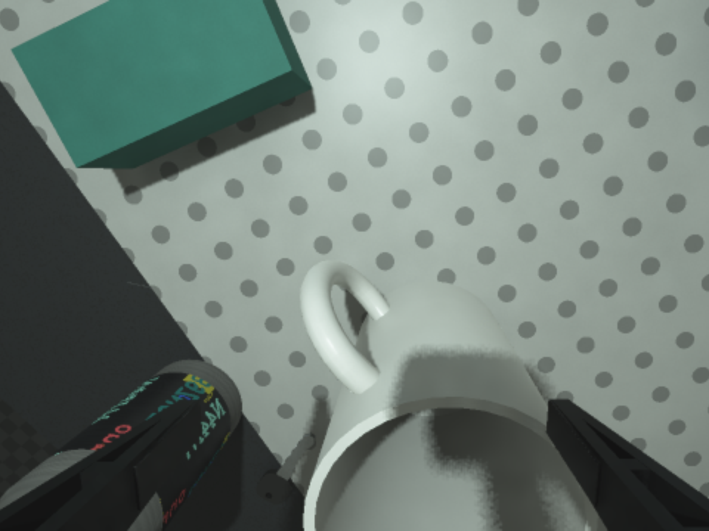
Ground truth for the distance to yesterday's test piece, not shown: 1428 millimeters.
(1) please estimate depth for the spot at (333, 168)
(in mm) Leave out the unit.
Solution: 203
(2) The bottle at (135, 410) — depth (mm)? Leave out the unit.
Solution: 188
